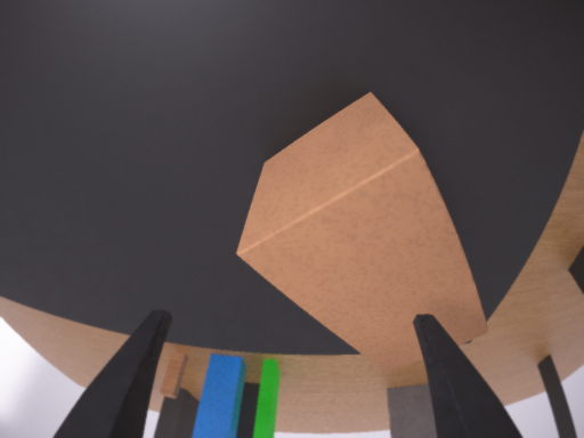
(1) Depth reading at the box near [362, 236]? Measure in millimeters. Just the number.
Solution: 103
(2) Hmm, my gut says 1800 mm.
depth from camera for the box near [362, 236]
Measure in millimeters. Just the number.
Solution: 103
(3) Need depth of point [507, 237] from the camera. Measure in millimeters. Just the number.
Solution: 205
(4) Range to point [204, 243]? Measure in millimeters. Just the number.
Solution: 228
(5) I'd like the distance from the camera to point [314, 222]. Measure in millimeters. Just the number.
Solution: 101
